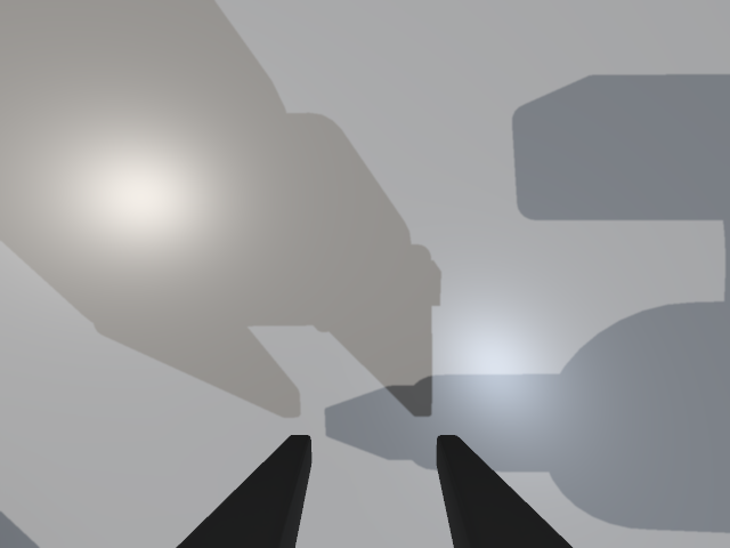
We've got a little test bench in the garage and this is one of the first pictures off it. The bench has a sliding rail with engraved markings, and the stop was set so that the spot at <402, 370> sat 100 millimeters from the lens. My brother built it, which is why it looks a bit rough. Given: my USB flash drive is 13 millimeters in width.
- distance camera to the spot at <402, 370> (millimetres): 100
